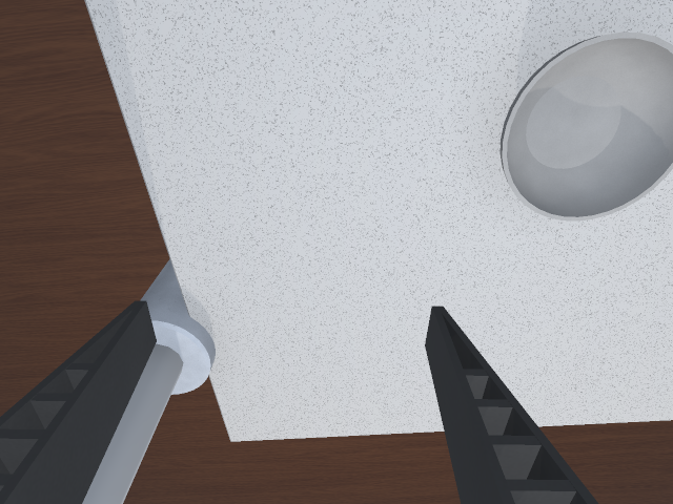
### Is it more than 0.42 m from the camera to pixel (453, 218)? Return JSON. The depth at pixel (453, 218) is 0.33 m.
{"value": false}

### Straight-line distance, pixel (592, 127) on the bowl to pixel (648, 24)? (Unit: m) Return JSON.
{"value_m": 0.06}

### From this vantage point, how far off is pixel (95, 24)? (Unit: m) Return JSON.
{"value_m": 0.27}

